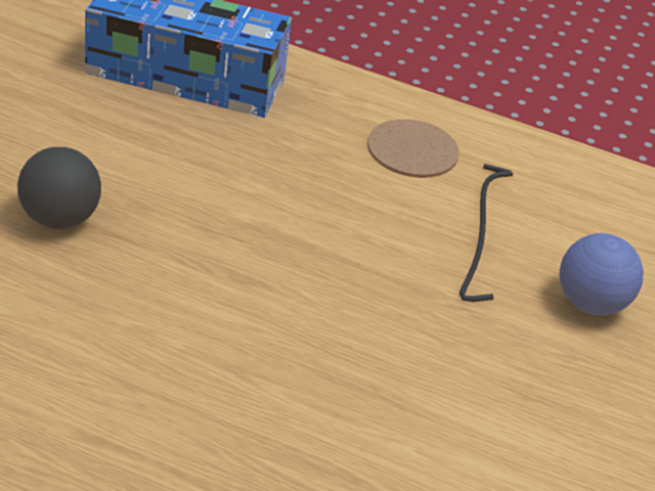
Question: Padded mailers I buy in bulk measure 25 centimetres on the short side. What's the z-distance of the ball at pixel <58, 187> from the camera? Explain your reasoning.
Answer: Physical size ≈ 6.4 cm
Edges: (17, 187), (100, 187)
Apparent size = 100 - 17 = 83 px
Focal length ≈ 1270 px
Depth = focal length × physical size / apparent size = 1270 × 6.4 / 83 = 97.9 cm
